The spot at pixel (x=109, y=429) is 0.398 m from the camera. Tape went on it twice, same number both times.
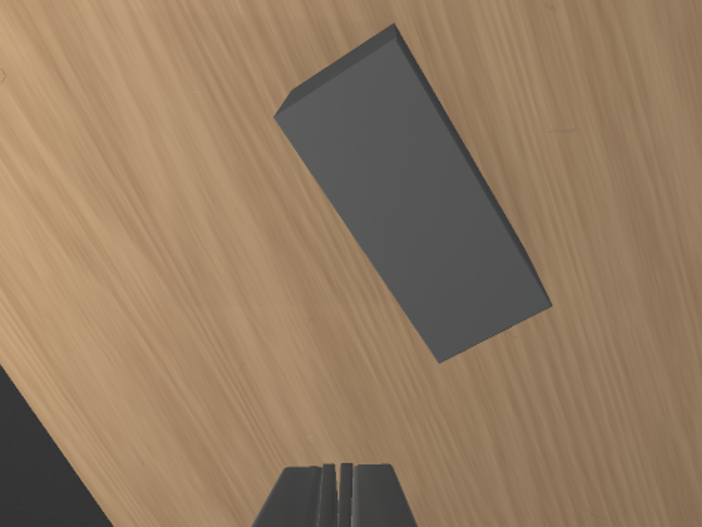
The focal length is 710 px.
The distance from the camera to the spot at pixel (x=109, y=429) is 0.398 m.
